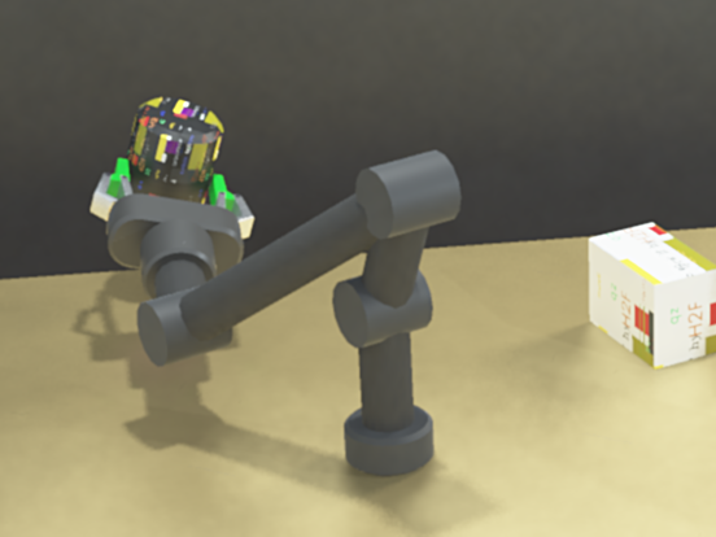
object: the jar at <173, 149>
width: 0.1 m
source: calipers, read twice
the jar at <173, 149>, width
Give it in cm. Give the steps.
Real size ≈ 10.0 cm, as given
There's nothing to calculate: the width is 10.0 cm.
